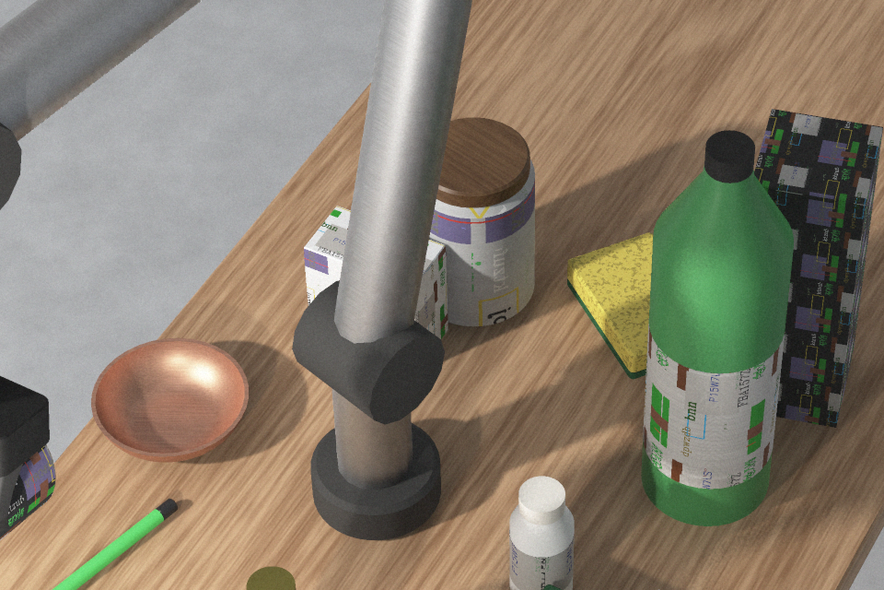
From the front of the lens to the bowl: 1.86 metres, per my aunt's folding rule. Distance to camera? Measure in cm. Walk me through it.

Distance ≈ 186.0 cm (from the question)
There's nothing to calculate: the depth is 186.0 cm.
